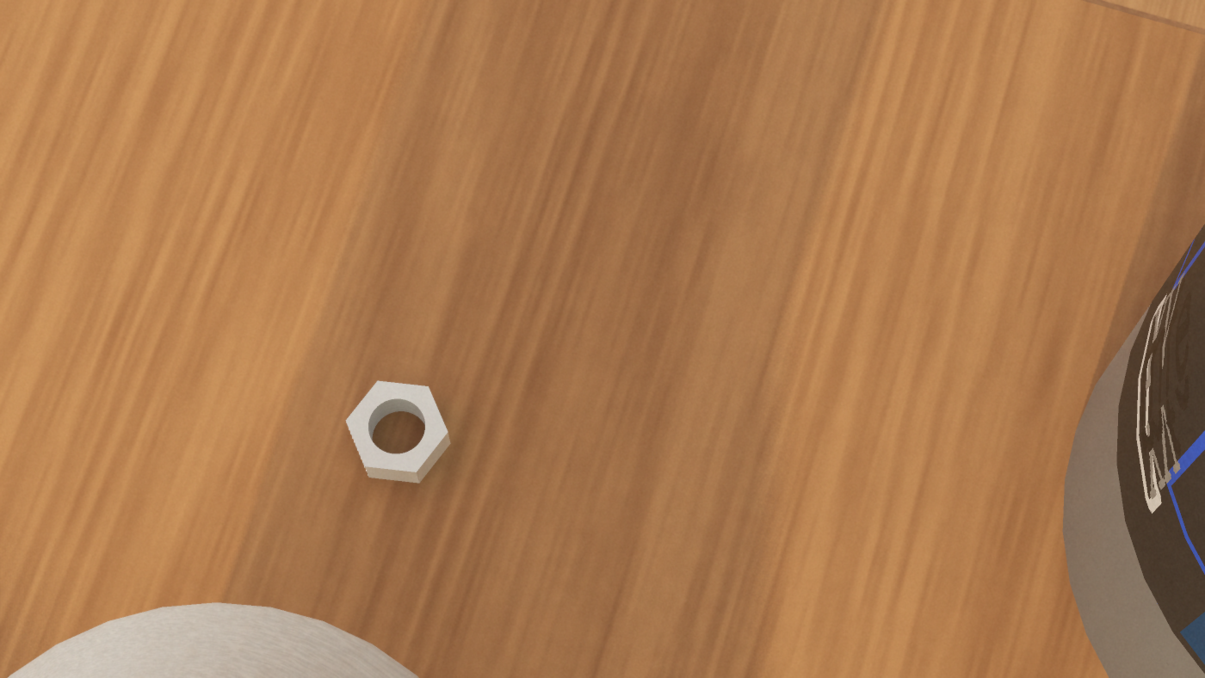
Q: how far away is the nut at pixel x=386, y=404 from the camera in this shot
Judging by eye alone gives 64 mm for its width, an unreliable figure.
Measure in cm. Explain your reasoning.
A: Real span: about 1.3 cm
Endpoints: (357, 448), (440, 414)
Span in the image = sqrt((440 - 357)^2 + (448 - 414)^2) = 90 px
Focal length: about 2510 px
Depth = focal length * real span / span in the image = 2510 * 1.3 / 90 = 36.3 cm
